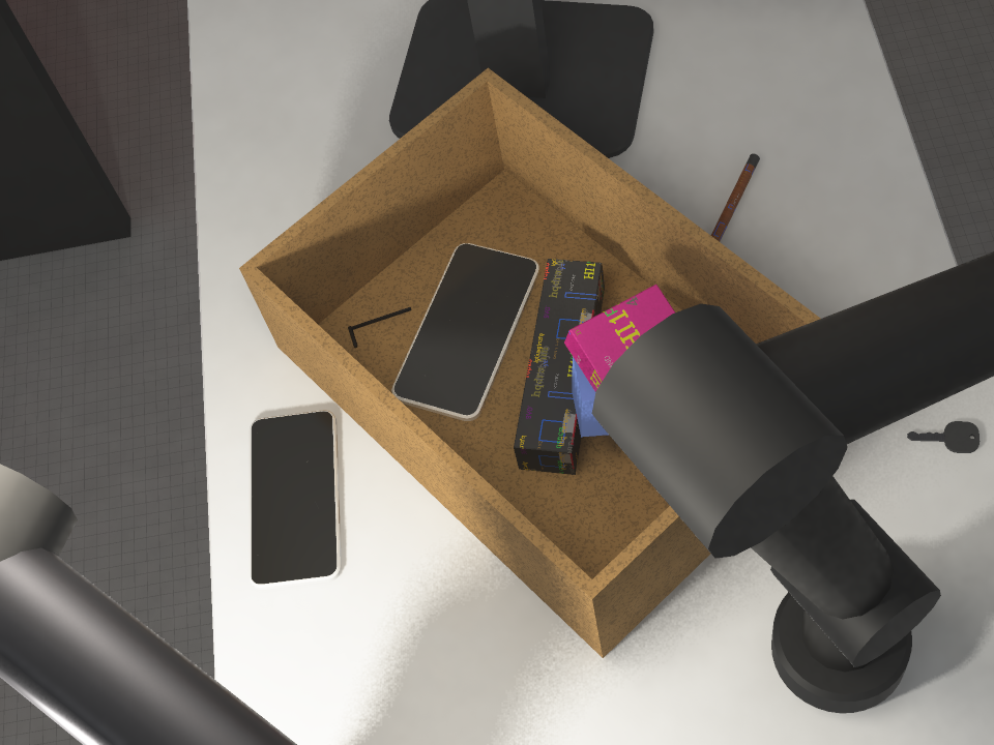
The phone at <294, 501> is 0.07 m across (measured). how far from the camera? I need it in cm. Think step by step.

Physical span = 7.0 cm (given)
Edges: (249, 501), (338, 498)
Apparent span = sqrt((338 - 249)^2 + (501 - 498)^2) = 89 px
Focal length: about 1490 px
Depth = focal length * physical span / apparent span = 1490 * 7.0 / 89 = 117.2 cm
